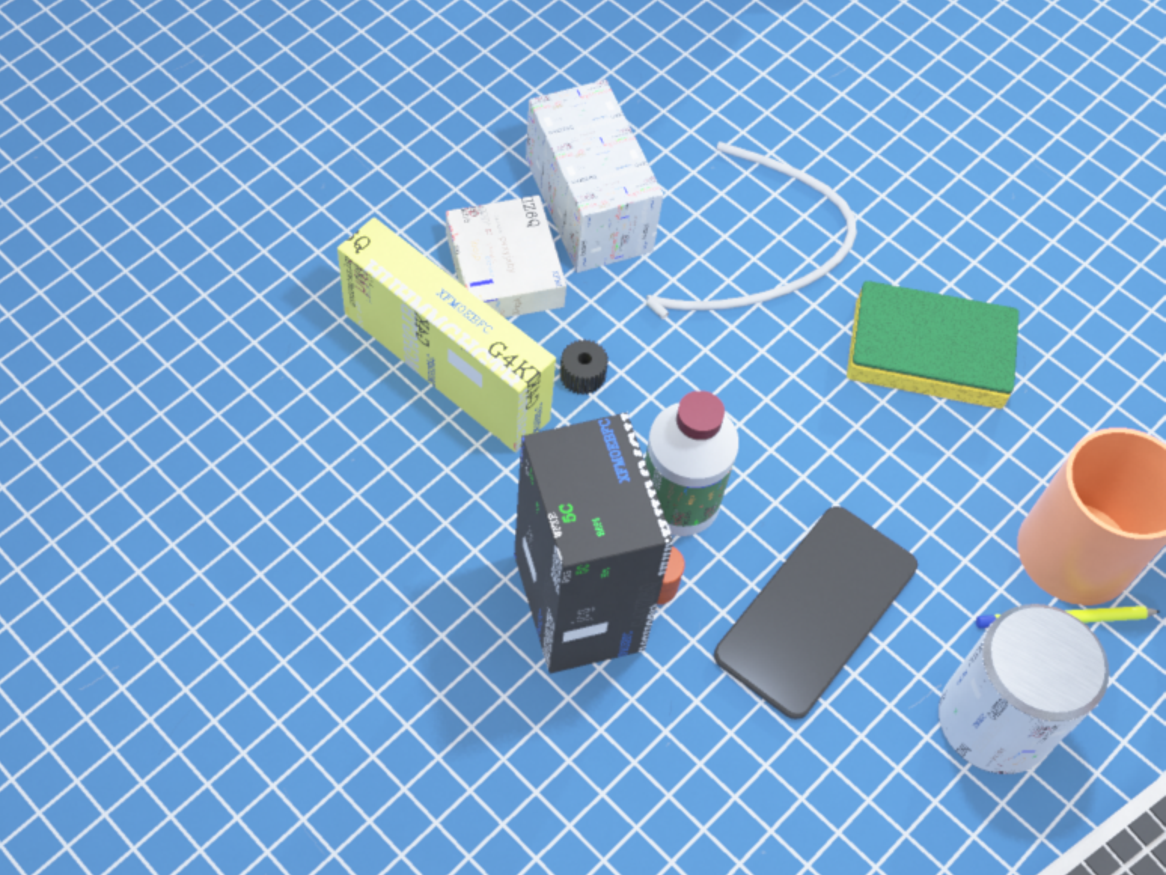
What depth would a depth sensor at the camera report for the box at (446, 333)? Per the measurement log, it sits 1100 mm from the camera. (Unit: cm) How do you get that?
Depth = 110.0 cm (given)
No estimate is needed, so the answer is 110.0 cm.
